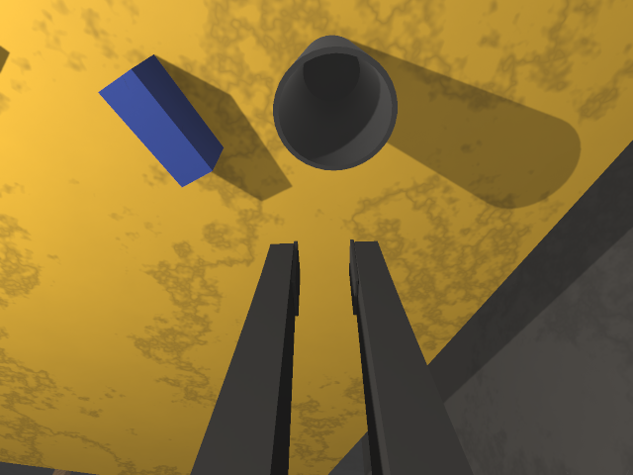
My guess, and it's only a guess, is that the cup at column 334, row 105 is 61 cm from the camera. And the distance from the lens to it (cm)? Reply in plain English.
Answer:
The cup at column 334, row 105 is at a depth of 27.7 cm.
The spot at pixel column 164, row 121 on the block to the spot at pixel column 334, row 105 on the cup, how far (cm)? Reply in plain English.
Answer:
The Euclidean distance from the spot at pixel column 164, row 121 on the block to the spot at pixel column 334, row 105 on the cup measures 12.1 cm.
